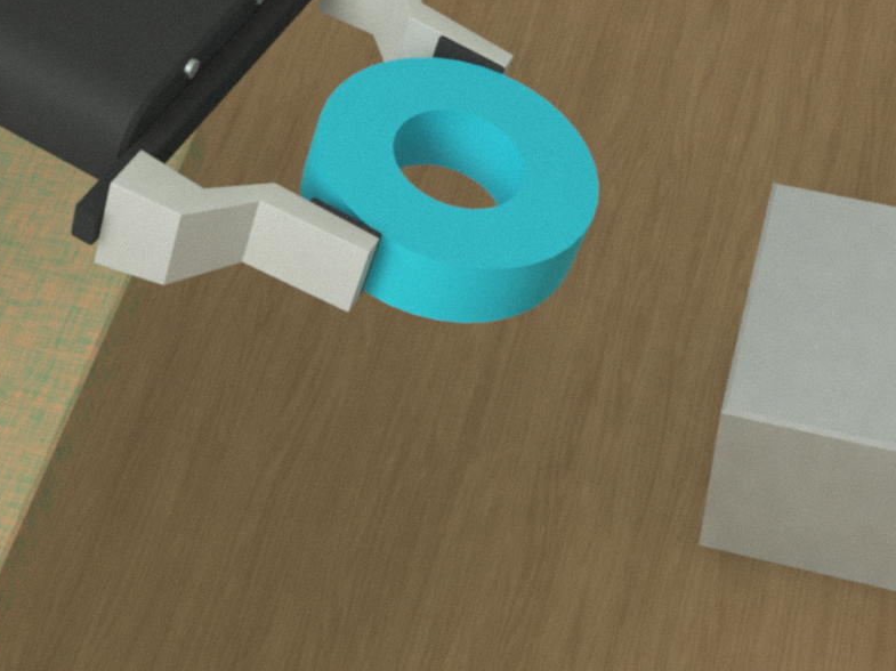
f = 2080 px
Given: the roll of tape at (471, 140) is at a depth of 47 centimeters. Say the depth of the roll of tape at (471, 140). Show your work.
Distance from the camera = 47.0 cm (from the question)
So the depth is 47.0 cm.
